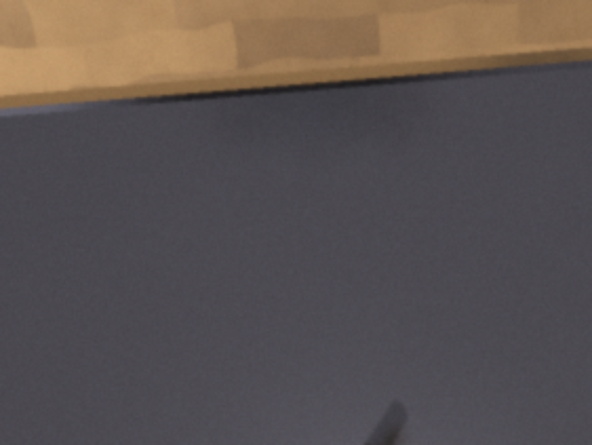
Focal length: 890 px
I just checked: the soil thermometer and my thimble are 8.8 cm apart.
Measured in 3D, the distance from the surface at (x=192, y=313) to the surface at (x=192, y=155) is 5 cm.
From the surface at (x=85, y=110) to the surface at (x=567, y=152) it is 15 cm.
